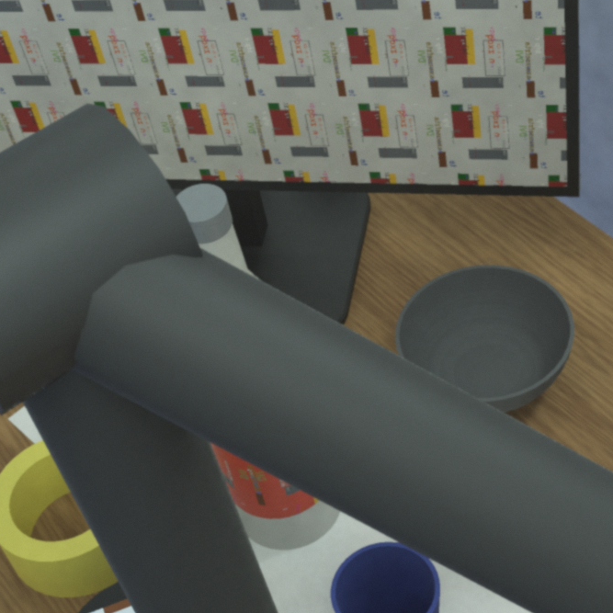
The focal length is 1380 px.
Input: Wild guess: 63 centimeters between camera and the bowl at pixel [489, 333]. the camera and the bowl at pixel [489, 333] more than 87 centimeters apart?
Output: Yes.
